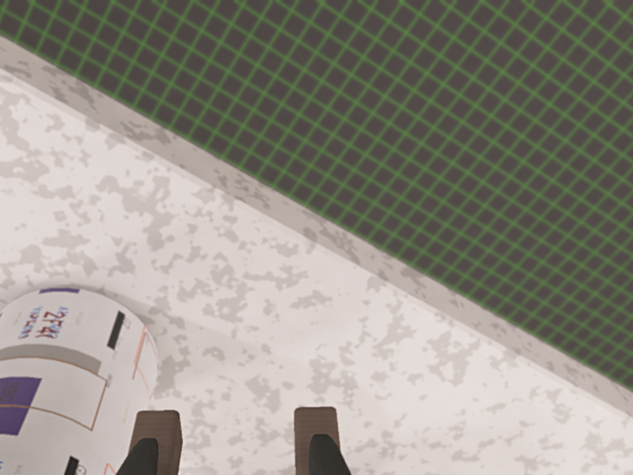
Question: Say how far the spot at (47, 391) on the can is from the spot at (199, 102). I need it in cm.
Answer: 89.9 cm

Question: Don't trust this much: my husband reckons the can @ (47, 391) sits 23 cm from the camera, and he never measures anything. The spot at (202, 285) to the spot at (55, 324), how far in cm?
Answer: 6.1 cm

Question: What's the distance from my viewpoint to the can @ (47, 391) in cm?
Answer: 24.8 cm

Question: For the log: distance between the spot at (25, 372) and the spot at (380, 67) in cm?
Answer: 90.9 cm

